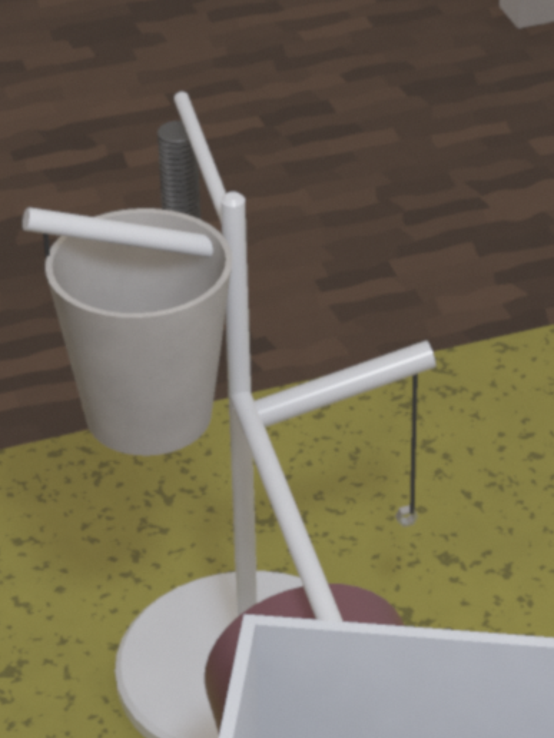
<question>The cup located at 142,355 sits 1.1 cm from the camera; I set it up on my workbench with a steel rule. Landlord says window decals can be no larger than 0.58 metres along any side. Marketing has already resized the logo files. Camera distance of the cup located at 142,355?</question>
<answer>I think there's been a mix-up: it looks like 1.1 metres, not 1.1 cm.</answer>
